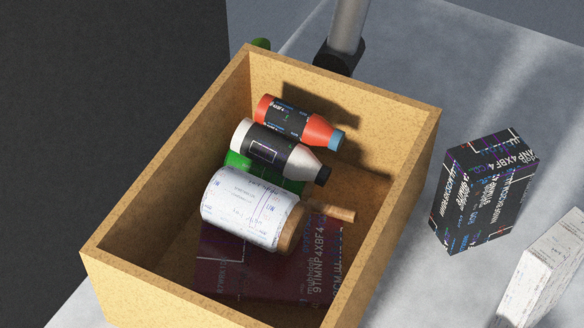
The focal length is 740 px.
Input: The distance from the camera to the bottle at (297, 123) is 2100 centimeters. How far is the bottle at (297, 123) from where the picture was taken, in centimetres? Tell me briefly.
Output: I think there's been a mix-up: it looks like 100 centimeters, not 2100 centimeters.
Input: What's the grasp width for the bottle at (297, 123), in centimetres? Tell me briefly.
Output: It measures about 4 centimeters.
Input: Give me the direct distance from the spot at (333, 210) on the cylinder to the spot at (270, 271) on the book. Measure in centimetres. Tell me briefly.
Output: About 12 centimeters apart.
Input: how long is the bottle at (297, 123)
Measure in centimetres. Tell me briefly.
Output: Roughly 13 centimeters at its longest.
